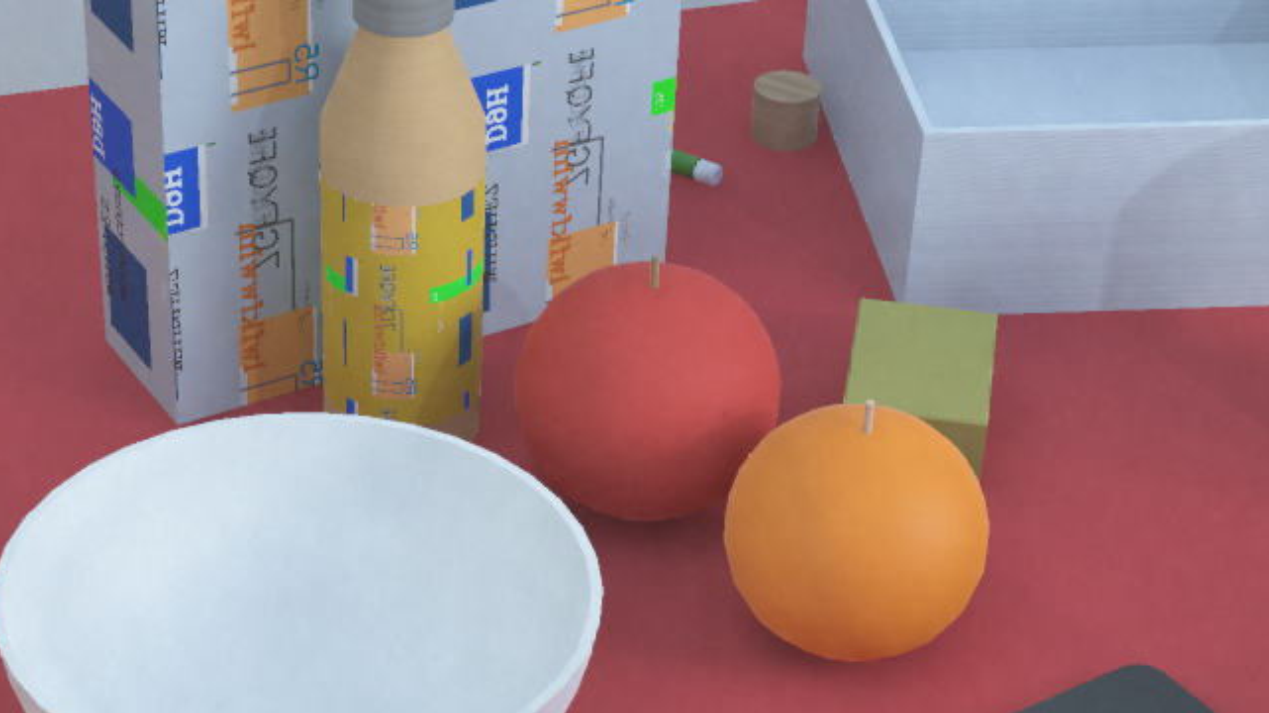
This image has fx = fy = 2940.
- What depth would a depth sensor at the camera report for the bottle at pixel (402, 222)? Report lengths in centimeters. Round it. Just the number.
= 88
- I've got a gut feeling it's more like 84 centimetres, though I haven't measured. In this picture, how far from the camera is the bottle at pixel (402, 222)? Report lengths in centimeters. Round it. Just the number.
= 88
